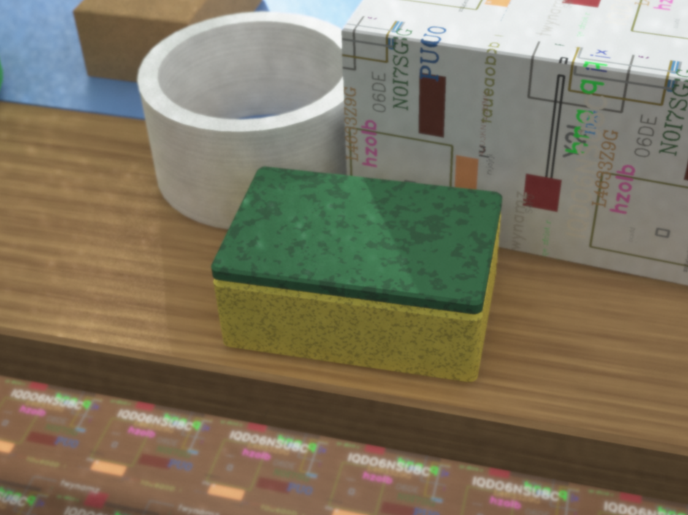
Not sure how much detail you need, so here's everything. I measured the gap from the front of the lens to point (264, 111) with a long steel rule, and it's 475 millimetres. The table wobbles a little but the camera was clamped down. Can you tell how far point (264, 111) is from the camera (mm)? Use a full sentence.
The distance between the lens and point (264, 111) is 475 millimetres.

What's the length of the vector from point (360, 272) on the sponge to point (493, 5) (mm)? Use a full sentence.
The 3D distance between point (360, 272) on the sponge and point (493, 5) comes to 113 millimetres.

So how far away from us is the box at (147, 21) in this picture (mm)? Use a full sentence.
Along the camera's viewing axis, the box at (147, 21) is 475 millimetres out.

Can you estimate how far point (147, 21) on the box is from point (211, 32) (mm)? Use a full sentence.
The vector from point (147, 21) on the box to point (211, 32) has a length of 49 millimetres.

